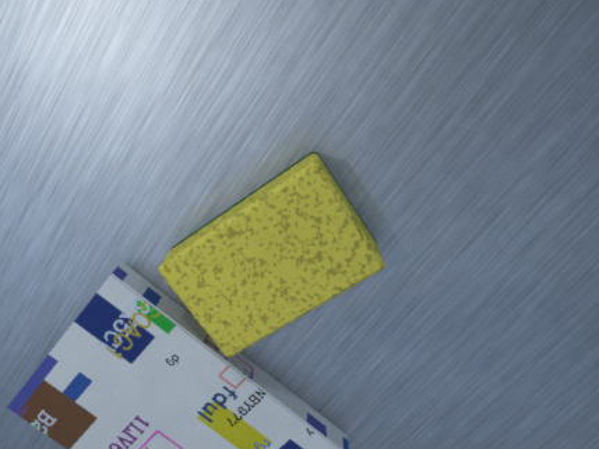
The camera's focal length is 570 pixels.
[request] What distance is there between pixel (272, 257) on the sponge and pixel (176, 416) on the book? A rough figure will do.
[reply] Around 12 cm, point to point.
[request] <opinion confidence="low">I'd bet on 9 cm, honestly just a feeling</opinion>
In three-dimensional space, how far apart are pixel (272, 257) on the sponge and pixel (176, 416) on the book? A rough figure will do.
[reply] My estimate is 12 cm.
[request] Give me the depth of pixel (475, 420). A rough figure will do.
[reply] Somewhere near 35 cm.
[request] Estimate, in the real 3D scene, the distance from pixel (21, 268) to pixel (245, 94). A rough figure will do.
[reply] The distance is about 17 cm.
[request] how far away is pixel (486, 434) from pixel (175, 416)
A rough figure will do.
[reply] It comes to 19 cm.
